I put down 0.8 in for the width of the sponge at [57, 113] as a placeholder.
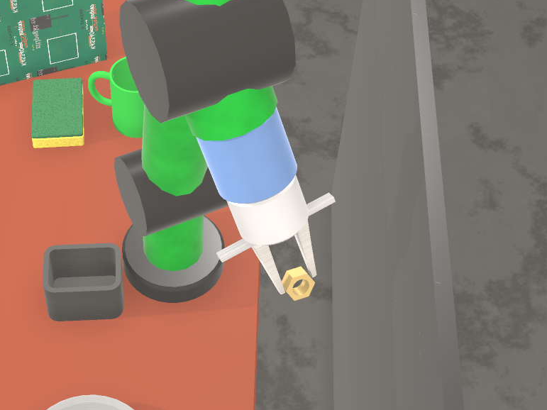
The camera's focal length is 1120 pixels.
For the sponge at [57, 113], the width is 2.9 in.
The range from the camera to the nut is 40.3 in.
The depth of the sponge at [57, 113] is 62.9 in.
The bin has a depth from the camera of 56.7 in.
